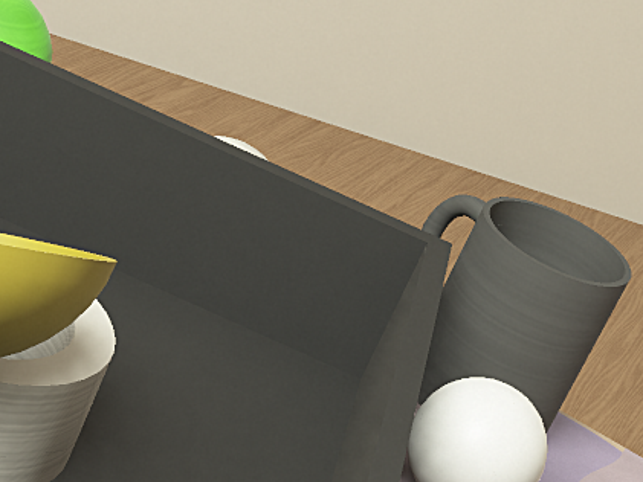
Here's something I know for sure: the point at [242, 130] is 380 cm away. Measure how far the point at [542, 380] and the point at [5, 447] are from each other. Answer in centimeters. 29.9
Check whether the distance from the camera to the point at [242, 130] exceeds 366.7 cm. yes
